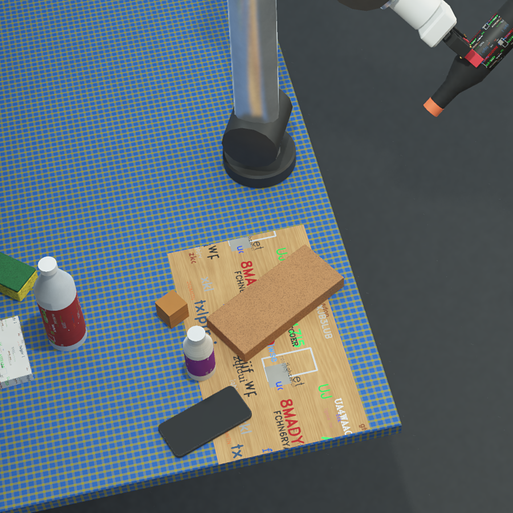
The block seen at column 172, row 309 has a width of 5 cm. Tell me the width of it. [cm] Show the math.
Actual size = 5.0 cm (from the question)
So the width is 5.0 cm.
